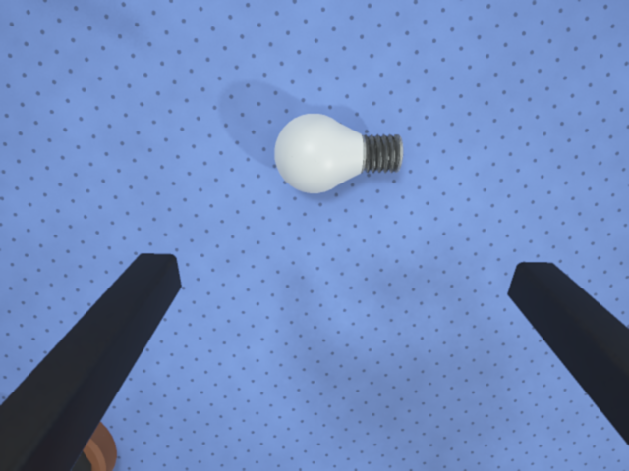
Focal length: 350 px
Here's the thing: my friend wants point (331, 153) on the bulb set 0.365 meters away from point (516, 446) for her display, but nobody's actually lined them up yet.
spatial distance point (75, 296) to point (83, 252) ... 0.038 meters
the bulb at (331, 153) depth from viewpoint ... 0.21 meters
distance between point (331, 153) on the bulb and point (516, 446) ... 0.321 meters
